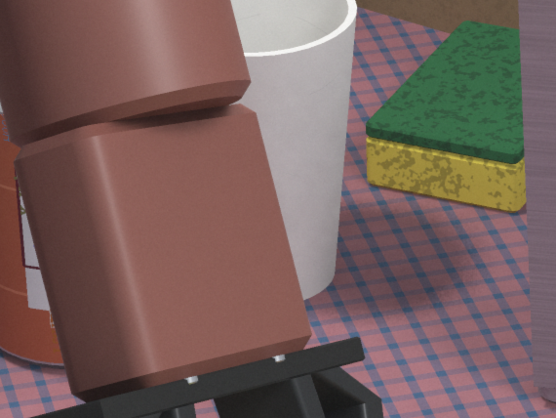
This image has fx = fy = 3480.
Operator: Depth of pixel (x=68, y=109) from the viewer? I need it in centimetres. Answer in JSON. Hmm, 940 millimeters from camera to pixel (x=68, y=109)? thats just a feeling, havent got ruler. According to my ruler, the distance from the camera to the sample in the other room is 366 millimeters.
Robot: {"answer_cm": 78.1}
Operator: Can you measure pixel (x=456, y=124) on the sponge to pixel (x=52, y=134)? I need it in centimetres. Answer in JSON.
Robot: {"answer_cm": 59.9}
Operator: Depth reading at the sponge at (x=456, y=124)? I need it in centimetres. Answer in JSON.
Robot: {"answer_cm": 137.3}
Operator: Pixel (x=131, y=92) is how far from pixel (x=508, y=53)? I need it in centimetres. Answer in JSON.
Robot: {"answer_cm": 66.1}
